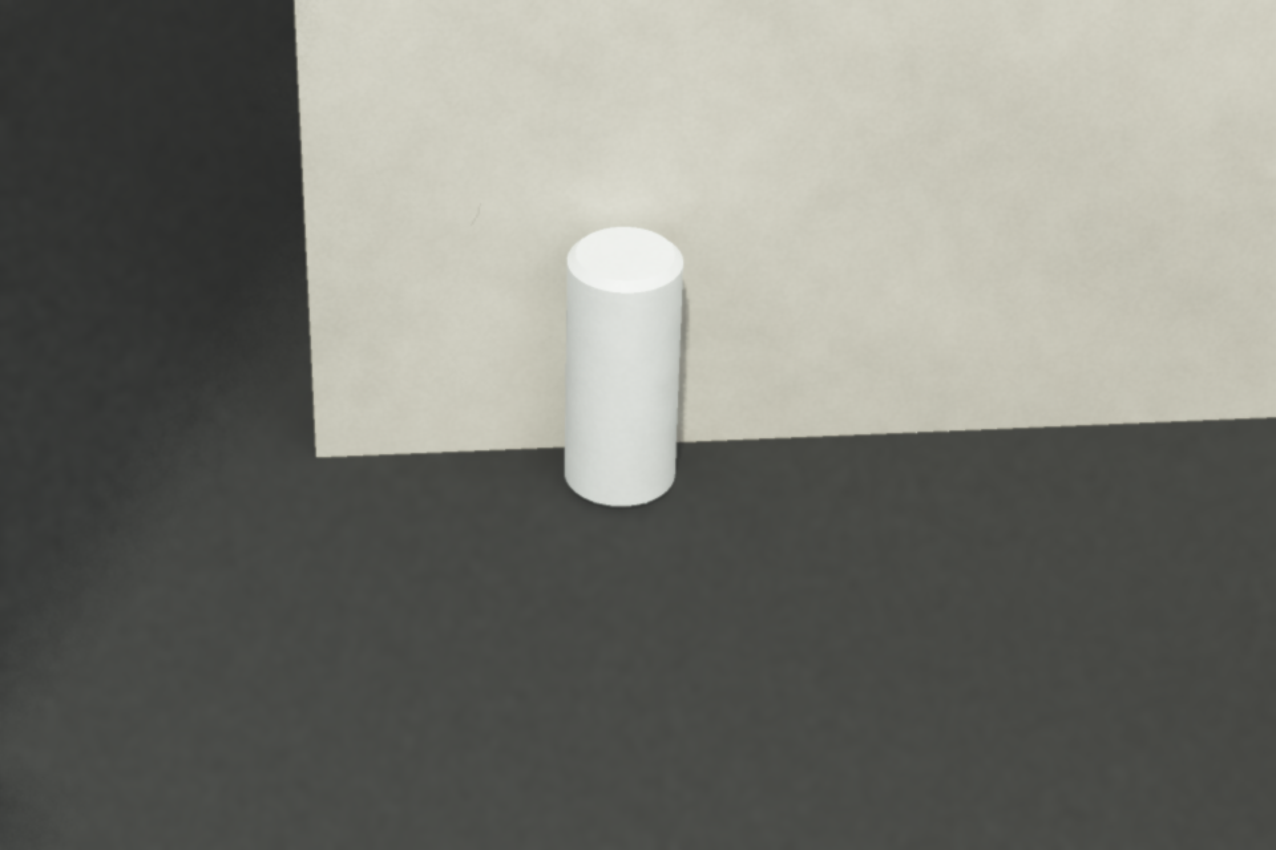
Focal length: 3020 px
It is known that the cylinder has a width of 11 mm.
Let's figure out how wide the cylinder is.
11 mm

